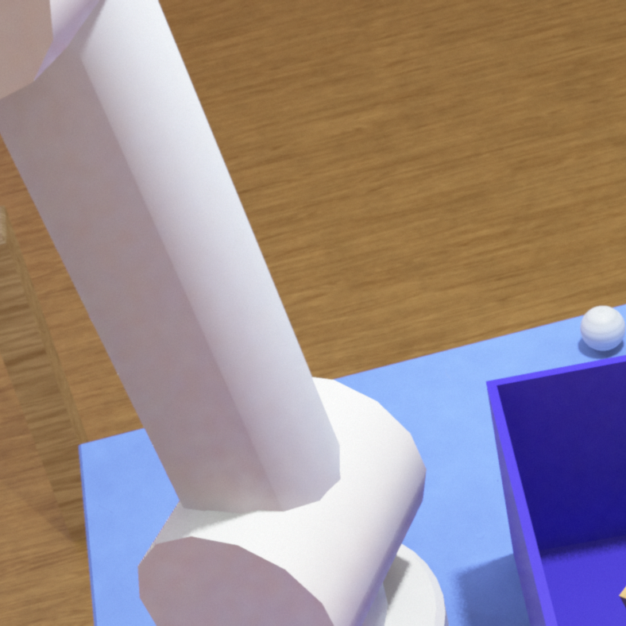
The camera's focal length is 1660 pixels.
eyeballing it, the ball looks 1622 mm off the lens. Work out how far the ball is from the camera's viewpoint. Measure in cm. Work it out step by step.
True size ≈ 2.6 cm
Opposite edges: (587, 312), (618, 344)
Size in pixels = √((618 - 587)² + (344 - 312)²) = 45 px
Depth = focal length × true size / size in pixels = 1660 × 2.6 / 45 = 95.9 cm
